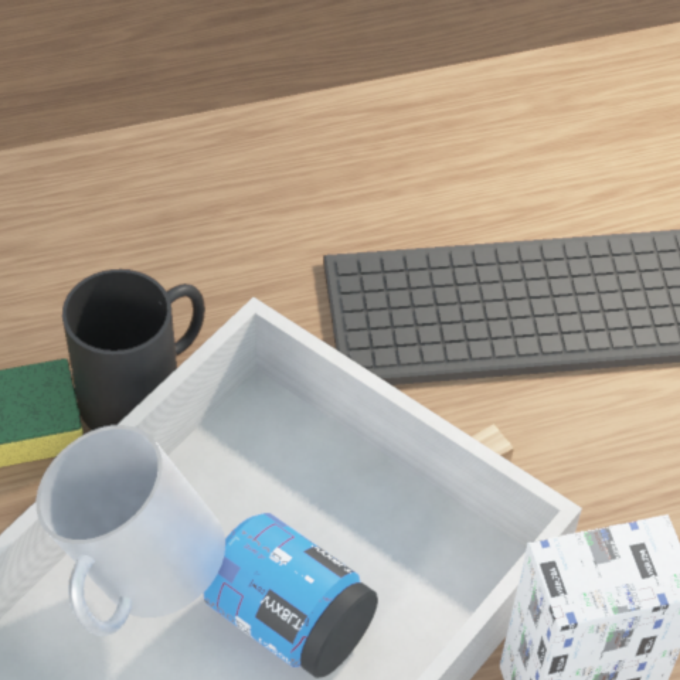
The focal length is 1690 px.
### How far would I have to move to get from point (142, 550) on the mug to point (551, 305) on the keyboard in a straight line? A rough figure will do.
17 inches

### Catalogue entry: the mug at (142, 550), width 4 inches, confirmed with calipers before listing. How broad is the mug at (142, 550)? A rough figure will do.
4 inches

